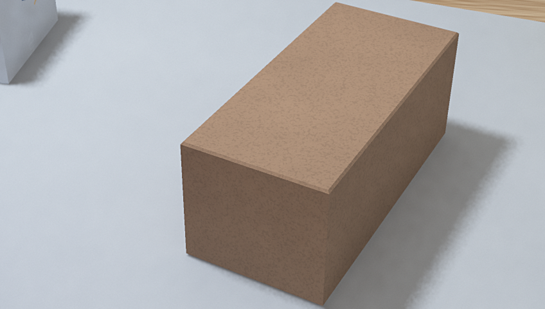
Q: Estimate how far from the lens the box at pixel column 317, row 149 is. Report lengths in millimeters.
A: 308
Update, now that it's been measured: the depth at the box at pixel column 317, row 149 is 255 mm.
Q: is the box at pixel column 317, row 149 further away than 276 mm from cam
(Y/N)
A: N
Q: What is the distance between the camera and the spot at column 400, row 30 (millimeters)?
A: 309
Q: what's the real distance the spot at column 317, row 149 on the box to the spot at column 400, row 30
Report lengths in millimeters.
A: 73
